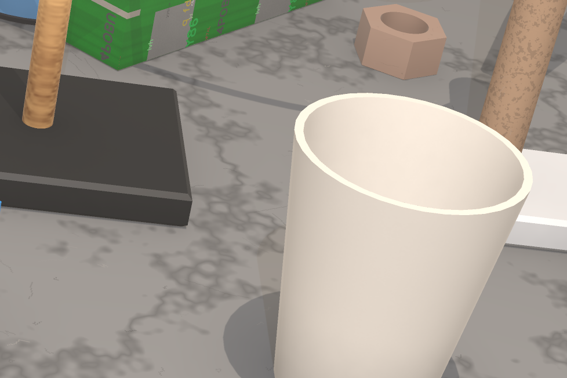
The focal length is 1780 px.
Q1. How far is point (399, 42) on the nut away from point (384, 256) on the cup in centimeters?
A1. about 30.9 centimeters

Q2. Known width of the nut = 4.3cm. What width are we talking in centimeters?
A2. 4.3 centimeters

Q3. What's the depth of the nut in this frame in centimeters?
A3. about 86.1 centimeters

